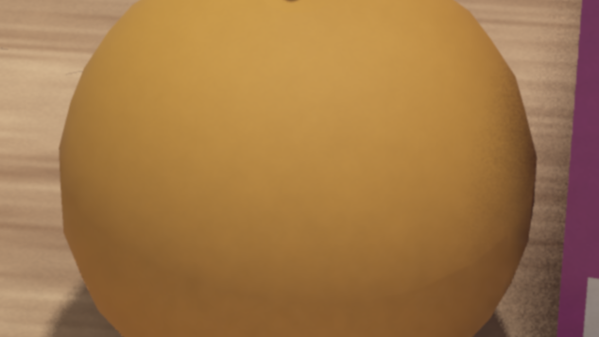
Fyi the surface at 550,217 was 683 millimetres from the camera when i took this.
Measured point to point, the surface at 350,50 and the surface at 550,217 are 129 millimetres apart.
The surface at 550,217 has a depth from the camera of 683 millimetres.
